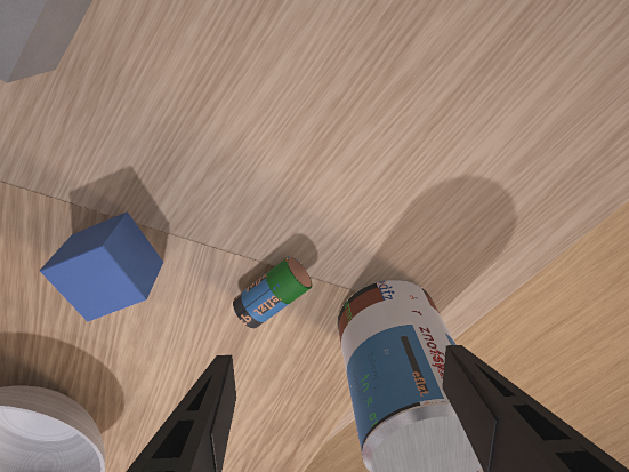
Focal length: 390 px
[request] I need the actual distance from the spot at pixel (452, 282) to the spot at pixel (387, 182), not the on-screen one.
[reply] Approx. 3.9 in
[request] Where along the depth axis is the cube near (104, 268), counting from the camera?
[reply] Approx. 8.3 in
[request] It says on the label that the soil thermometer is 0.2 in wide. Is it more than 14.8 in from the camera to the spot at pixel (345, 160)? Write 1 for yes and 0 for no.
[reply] 0
